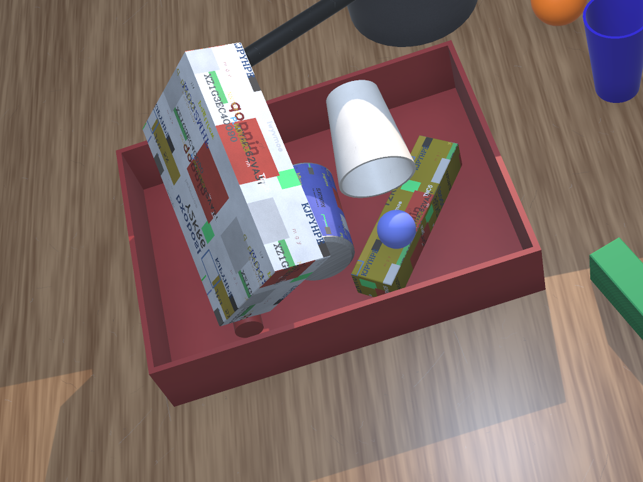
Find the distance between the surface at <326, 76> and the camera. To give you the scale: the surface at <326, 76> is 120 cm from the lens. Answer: 120 cm
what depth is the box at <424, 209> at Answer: 102.7 cm
